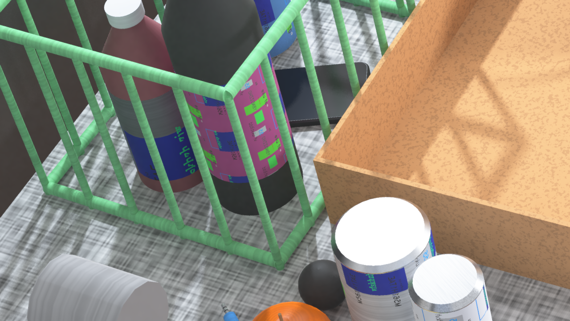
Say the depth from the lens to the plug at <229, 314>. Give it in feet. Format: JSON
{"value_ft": 5.1}
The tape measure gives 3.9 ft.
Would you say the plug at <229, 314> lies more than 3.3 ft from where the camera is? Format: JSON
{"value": true}
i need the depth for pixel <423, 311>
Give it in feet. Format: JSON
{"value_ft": 3.4}
